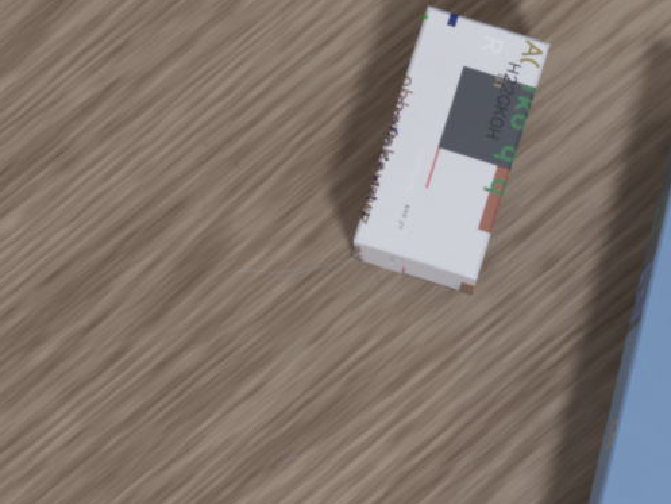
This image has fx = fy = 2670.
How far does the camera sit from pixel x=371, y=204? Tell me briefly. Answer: Roughly 0.7 m from the viewpoint.
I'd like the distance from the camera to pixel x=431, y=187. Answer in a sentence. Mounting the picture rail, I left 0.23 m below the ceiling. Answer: The depth is 0.7 m.
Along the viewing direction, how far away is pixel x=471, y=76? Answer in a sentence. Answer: Pixel x=471, y=76 sits about 0.704 m away.
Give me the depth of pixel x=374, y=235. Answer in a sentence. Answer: It's roughly 0.699 m from the lens.
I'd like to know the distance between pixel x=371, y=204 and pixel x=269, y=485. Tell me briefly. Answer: Estimated: 0.084 m.
